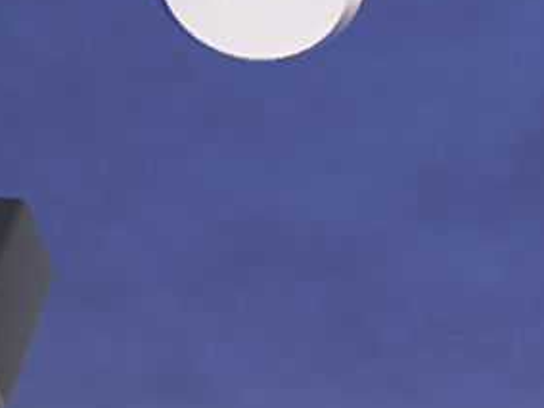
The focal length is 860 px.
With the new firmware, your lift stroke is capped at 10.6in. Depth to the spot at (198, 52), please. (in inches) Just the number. 15.2
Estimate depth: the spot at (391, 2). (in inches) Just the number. 14.1
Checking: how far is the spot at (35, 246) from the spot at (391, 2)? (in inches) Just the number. 10.6
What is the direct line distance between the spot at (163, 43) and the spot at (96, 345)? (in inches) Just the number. 9.6
